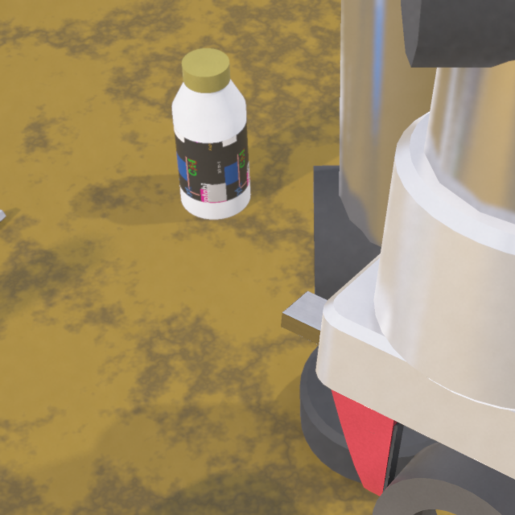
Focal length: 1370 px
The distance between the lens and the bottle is 88 cm.
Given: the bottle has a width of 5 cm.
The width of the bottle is 5 cm.
